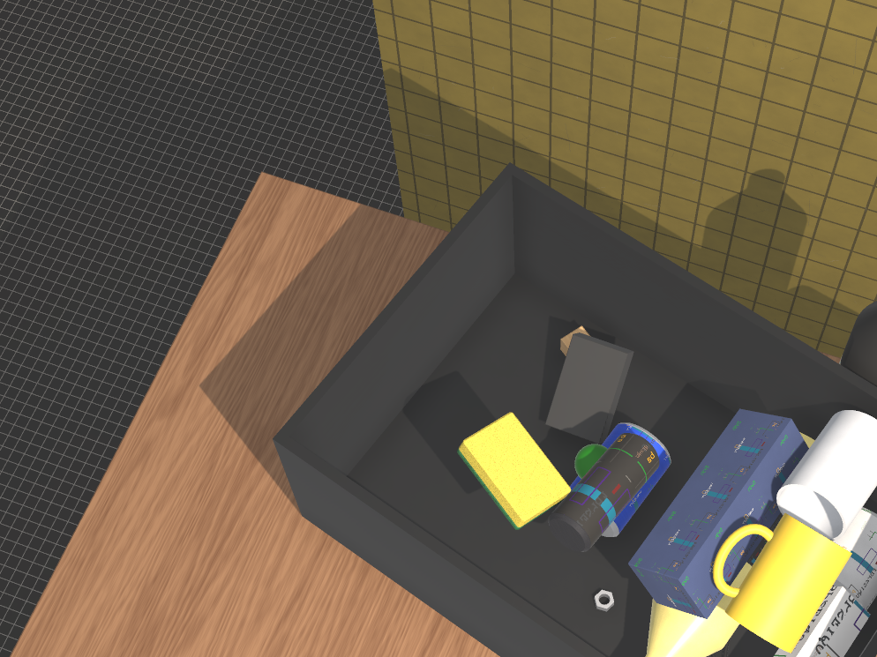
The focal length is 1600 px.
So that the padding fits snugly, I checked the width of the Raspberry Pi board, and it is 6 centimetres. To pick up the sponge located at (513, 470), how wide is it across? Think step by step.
Distance: about 162.5 cm
Edges: (486, 490), (540, 449)
Span in the image = sqrt((540 - 486)^2 + (490 - 449)^2) = 68 px
Real span = distance * span in the image / focal length = 162.5 * 68 / 1600 = 6.9 cm
